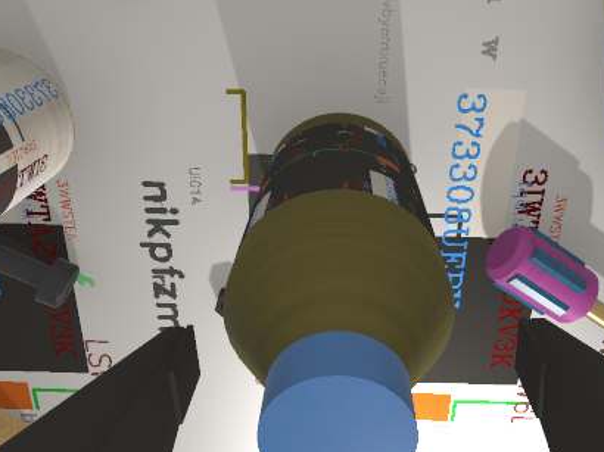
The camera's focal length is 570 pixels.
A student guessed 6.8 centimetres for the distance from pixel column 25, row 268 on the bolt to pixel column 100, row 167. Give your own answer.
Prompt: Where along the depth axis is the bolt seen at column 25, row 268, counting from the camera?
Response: 23.6 centimetres.

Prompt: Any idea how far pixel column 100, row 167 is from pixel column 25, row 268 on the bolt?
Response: 5.1 centimetres.

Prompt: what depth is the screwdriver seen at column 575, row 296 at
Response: 21.2 centimetres.

